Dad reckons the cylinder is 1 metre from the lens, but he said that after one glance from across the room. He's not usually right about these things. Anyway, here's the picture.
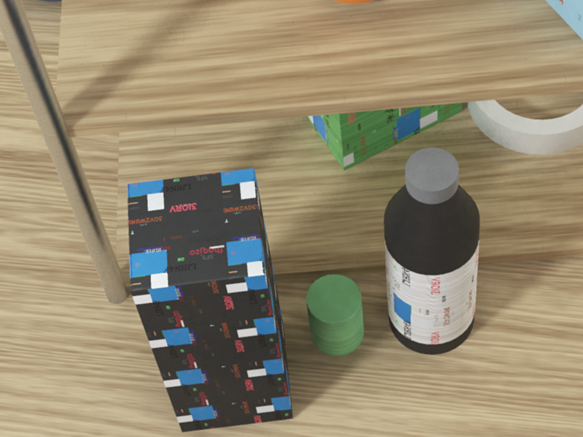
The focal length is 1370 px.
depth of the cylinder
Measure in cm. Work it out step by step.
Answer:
True size ≈ 3.4 cm
Edges: (308, 317), (362, 312)
Size in the image = √((362 − 308)² + (317 − 312)²) = 54 px
Depth = focal length × true size ÷ size in the image = 1370 × 3.4 ÷ 54 = 86.3 cm
